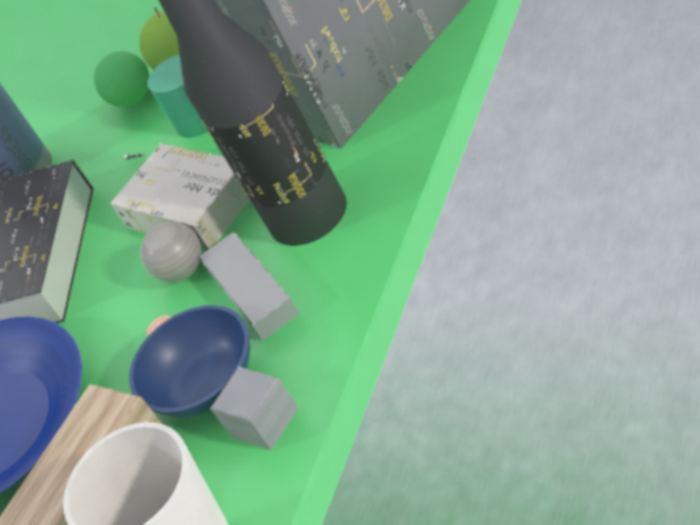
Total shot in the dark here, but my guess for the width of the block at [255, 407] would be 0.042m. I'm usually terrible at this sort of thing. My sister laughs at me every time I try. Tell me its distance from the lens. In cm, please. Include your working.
True span ~ 4.4 cm
Opposite edges: (225, 388), (285, 427)
Span in pixels = sqrt((285 - 225)**2 + (427 - 388)**2) = 72 px
Focal length ~ 1360 px
Distance = focal length * true span / span in pixels = 1360 * 4.4 / 72 = 83.1 cm
